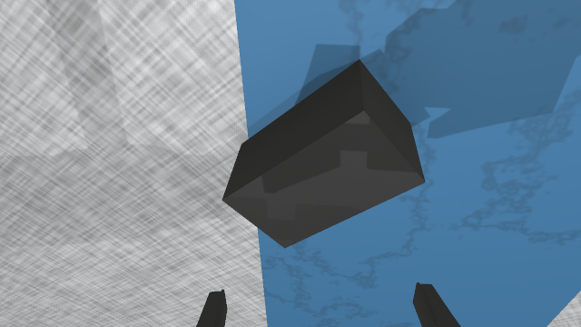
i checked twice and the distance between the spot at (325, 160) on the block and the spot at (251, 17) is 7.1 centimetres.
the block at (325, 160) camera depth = 15.1 centimetres.
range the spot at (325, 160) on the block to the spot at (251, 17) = 7.1 centimetres.
